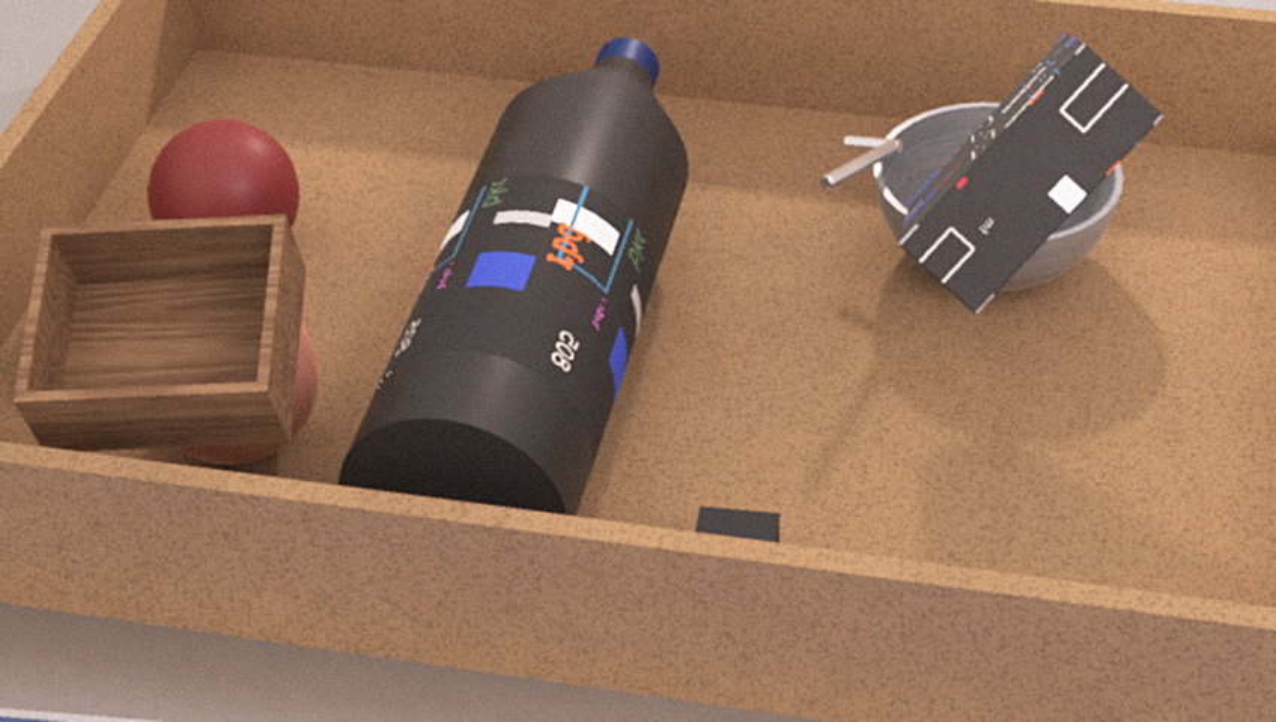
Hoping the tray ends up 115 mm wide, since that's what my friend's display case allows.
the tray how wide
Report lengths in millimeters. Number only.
102
